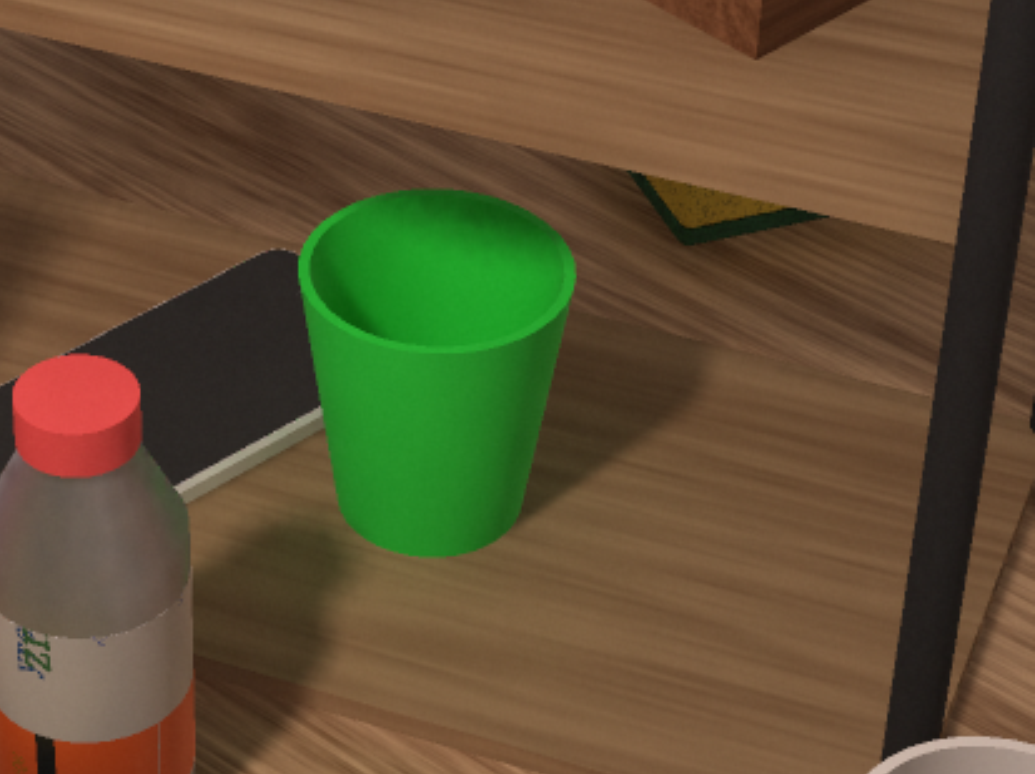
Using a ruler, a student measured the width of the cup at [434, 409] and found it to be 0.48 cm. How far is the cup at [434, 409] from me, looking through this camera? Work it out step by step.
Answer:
0.48 cm can't be right, so I'll go by the picture.
Physical size ≈ 6.4 cm
Edge pixels: (313, 343), (544, 398)
Size in pixels = √((544 − 313)² + (398 − 343)²) = 237 px
Focal length ≈ 3370 px
Distance from the camera = focal length × physical size / size in pixels = 3370 × 6.4 / 237 = 91.0 cm
